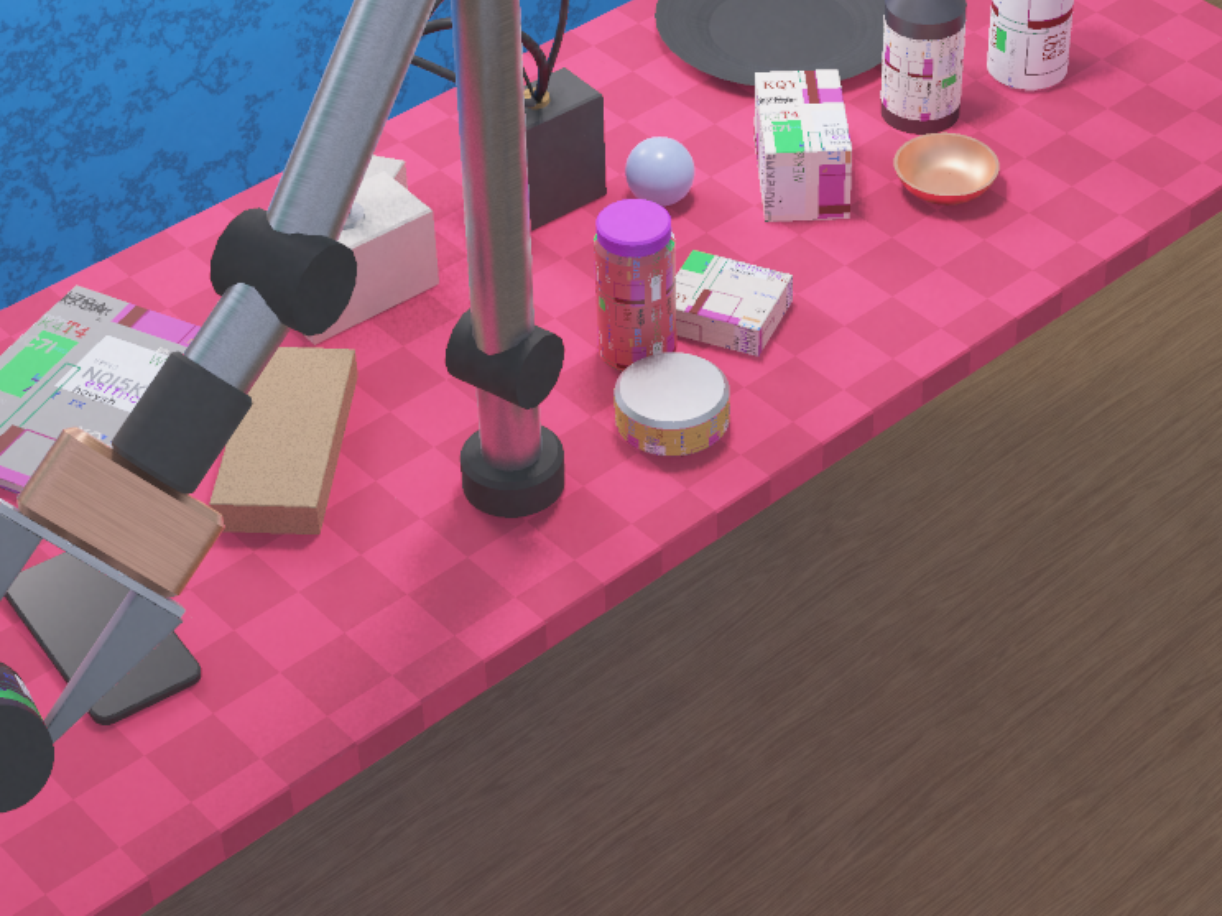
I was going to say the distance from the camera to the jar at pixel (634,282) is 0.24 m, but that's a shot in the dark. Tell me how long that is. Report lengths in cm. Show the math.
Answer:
Distance from the camera ≈ 202.8 cm
Opposite edges: (634, 199), (634, 360)
Size in pixels = 360 - 199 = 161 px
Focal length ≈ 2720 px
Real size = distance from the camera * size in pixels / focal length = 202.8 * 161 / 2720 = 12.0 cm
